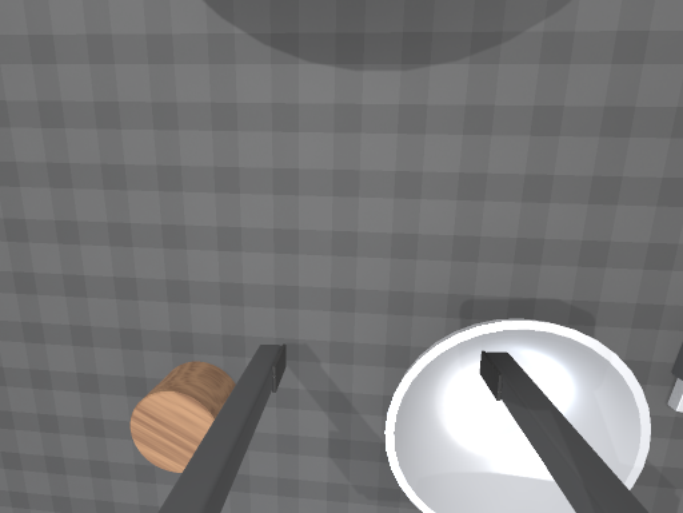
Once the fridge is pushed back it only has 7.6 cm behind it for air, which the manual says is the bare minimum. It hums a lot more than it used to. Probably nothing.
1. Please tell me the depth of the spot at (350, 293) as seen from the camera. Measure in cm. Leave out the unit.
14.9
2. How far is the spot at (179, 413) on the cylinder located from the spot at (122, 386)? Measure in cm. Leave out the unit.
4.7
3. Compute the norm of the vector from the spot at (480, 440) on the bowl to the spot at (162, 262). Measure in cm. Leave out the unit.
15
